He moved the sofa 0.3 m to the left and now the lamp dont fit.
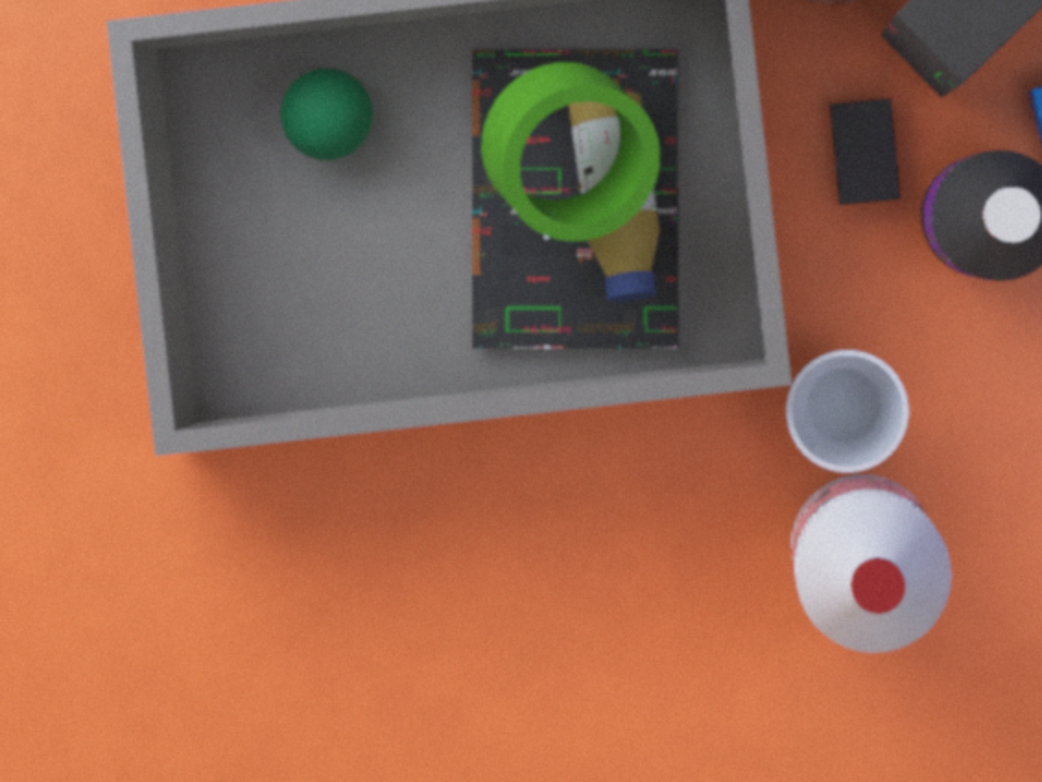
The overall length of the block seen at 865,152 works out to 0.06 m.
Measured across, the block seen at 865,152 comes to 0.04 m.
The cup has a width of 0.07 m.
